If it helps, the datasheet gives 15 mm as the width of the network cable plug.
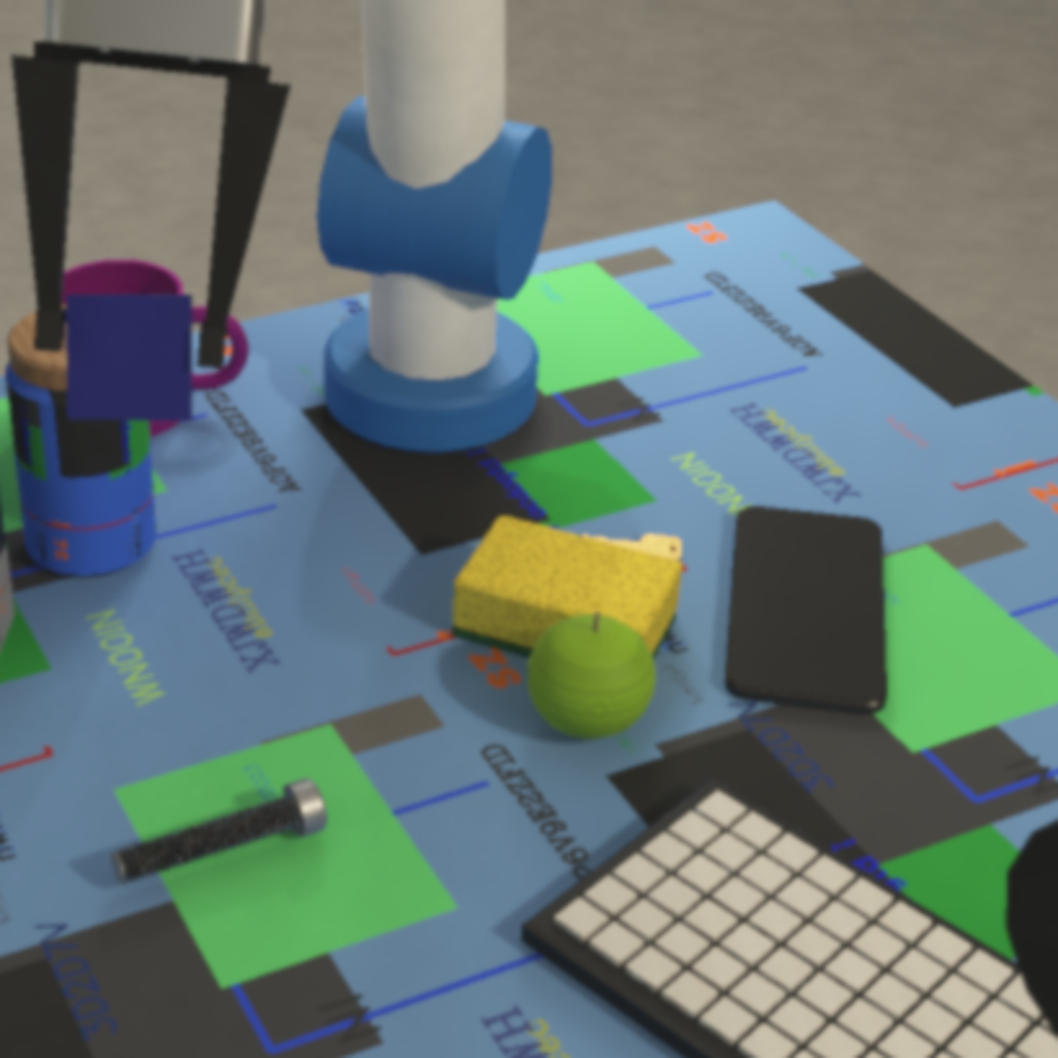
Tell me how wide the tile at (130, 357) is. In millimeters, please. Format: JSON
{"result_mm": 48}
